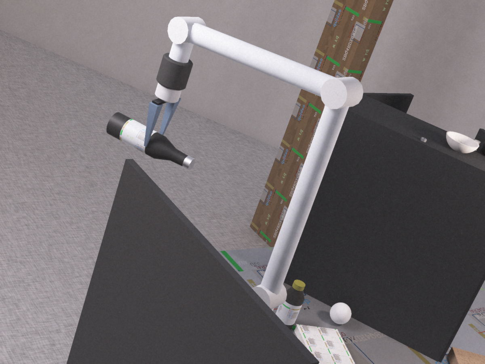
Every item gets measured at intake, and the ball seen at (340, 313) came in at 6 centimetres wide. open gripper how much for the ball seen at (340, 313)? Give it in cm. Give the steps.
True span = 6.0 cm (your figure)
There's nothing to calculate: the width is 6.0 cm.
